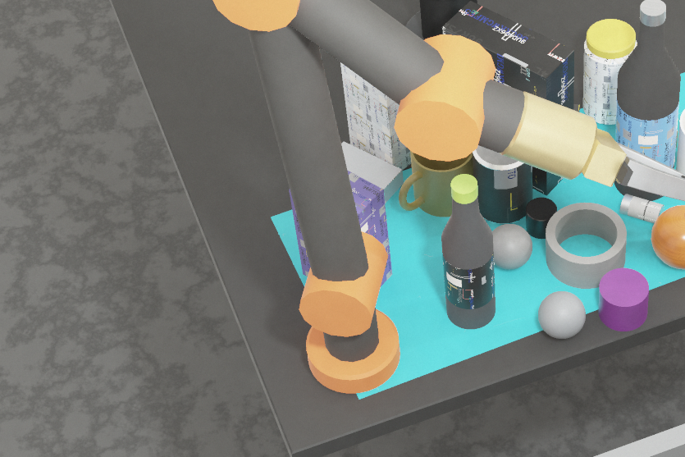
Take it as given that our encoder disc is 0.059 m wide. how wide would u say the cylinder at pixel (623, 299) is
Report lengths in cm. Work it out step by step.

Distance ~ 209.2 cm
Edge pixels: (599, 299), (648, 300)
Size in the image = sqrt((648 - 599)**2 + (300 - 299)**2) = 49 px
Focal length ~ 1770 px
Physical size = distance * size in the image / focal length = 209.2 * 49 / 1770 = 5.8 cm
